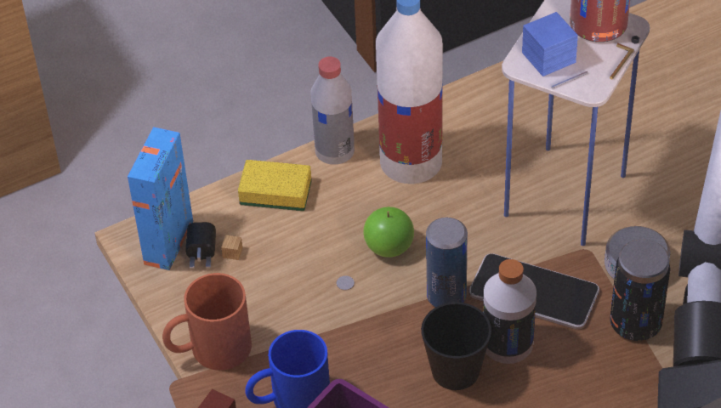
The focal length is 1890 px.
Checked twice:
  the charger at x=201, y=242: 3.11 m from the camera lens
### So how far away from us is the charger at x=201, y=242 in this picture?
3.11 m

